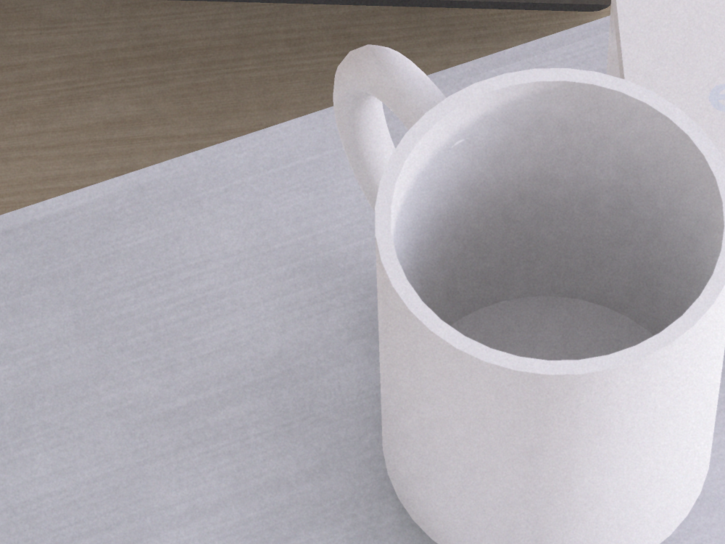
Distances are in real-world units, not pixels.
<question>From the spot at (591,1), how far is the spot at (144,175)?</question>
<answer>0.339 m</answer>
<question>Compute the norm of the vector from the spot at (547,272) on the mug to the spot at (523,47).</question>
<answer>0.069 m</answer>
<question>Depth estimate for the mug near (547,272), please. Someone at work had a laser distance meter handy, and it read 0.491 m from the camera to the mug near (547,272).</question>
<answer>0.491 m</answer>
